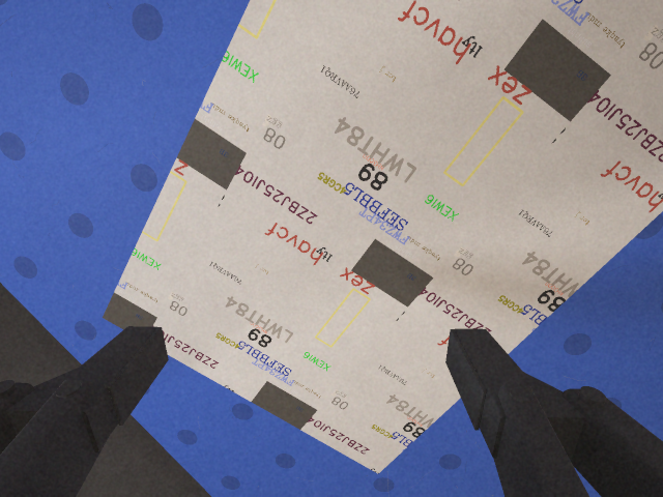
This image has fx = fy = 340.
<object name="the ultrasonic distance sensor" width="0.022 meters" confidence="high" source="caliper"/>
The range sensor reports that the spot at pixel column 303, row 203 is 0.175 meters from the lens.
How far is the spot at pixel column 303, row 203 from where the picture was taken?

0.175 meters

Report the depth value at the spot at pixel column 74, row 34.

around 0.157 meters

